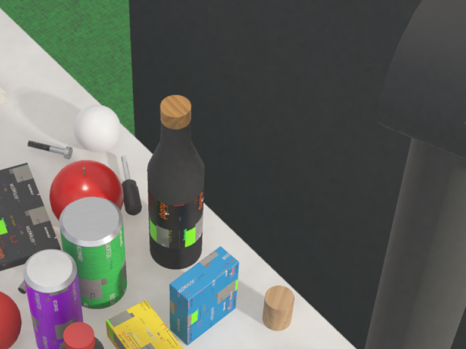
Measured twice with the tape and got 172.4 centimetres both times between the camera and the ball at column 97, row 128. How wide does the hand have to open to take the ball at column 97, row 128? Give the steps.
Distance from the camera: about 172.4 cm (given)
Endpoints: (80, 111), (113, 145)
Apparent size = sqrt((113 - 80)^2 + (145 - 111)^2) = 47 px
Focal length: about 1130 px
Physical size = distance from the camera * apparent size / focal length = 172.4 * 47 / 1130 = 7.2 cm
